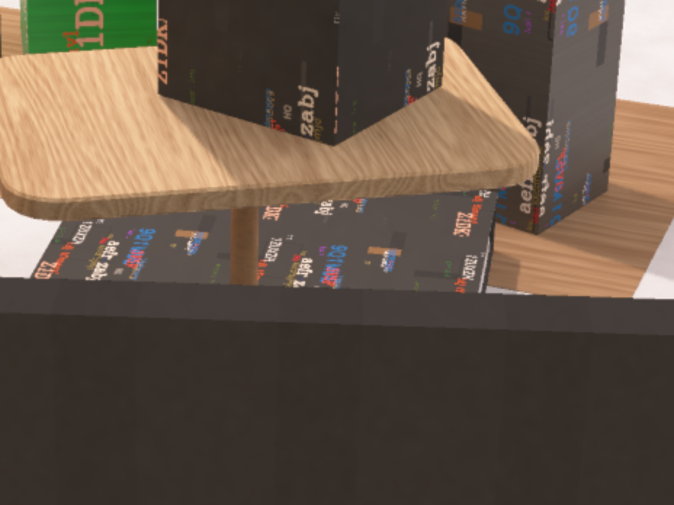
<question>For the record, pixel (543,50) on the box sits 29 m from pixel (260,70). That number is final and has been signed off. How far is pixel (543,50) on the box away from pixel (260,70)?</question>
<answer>That 29 m doesn't fit this picture. I'd estimate 29.2 cm.</answer>
